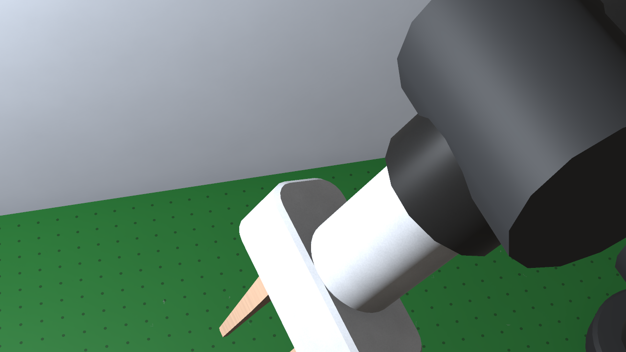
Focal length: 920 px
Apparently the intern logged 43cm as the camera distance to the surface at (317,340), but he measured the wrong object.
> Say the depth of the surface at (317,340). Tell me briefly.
The z-distance from the camera to the surface at (317,340) is 49.6cm.
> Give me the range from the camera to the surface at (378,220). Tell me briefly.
The surface at (378,220) is at a depth of 45.9cm.
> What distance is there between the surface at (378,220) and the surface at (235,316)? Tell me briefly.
The distance from the surface at (378,220) to the surface at (235,316) is 16cm.
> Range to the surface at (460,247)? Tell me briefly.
Along the camera's viewing axis, the surface at (460,247) is 43.8cm out.
